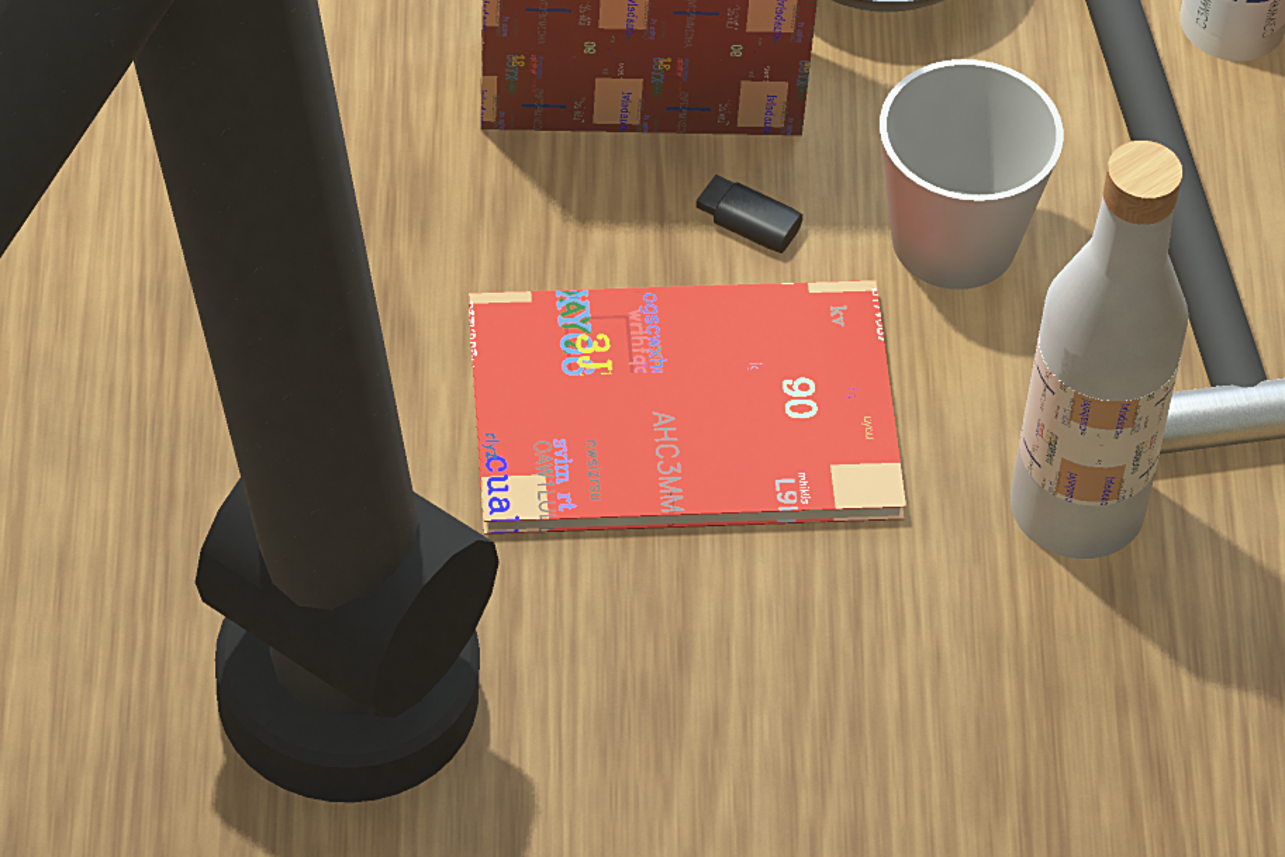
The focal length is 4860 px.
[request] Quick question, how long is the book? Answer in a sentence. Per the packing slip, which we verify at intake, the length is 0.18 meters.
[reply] I'll go with the given 0.18 meters.
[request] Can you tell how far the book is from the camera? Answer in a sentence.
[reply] It's 2.1 meters away.
